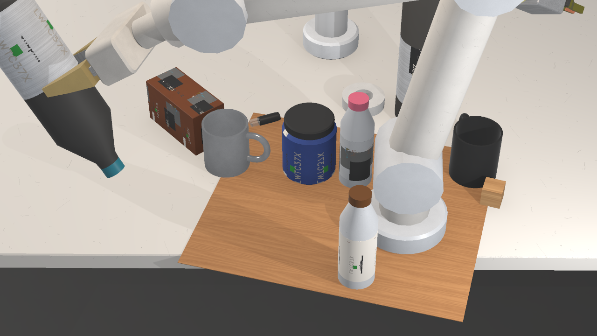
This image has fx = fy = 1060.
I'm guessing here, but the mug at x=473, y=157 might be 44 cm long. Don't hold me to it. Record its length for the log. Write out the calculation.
Depth ≈ 161.5 cm
Endpoints: (469, 187), (480, 116)
Apparent size = sqrt((480 - 469)^2 + (187 - 116)^2) = 72 px
Physical size = depth * apparent size / focal length = 161.5 * 72 / 1060 = 11.0 cm
